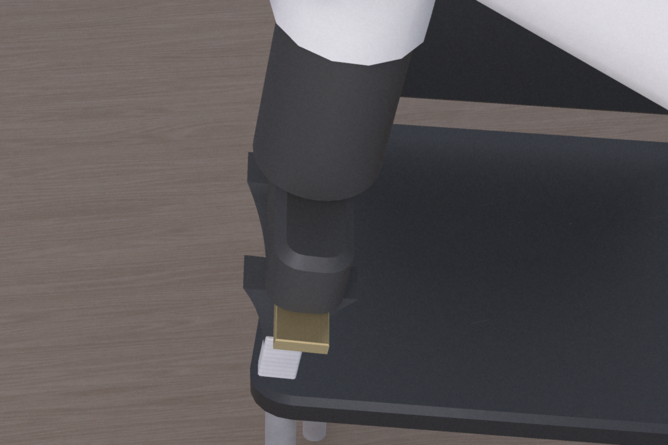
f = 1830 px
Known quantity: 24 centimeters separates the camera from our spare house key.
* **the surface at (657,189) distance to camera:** 184 centimeters
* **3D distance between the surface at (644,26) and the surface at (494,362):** 119.4 centimeters
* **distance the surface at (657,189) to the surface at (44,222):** 97.3 centimeters
